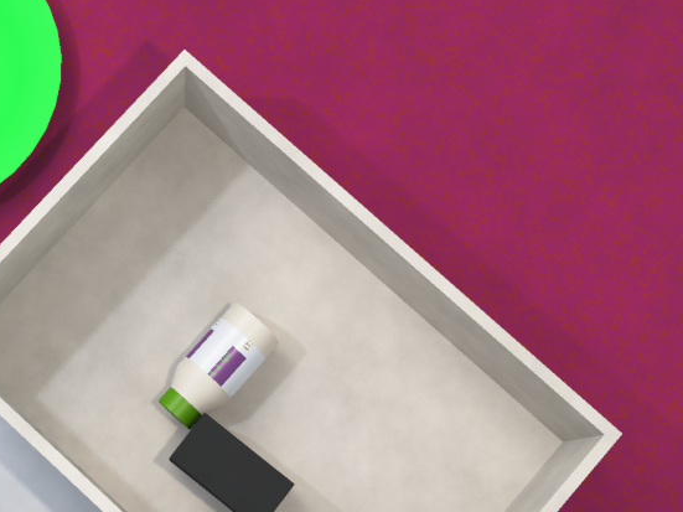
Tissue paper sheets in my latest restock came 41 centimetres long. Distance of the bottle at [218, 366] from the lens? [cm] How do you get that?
Real size ~ 4.2 cm
Edge pixels: (193, 347), (238, 388)
Apparent size = sqrt((238 - 193)**2 + (388 - 347)**2) = 61 px
Focal length ~ 1660 px
Distance from the camera = focal length * real size / apparent size = 1660 * 4.2 / 61 = 114.3 cm
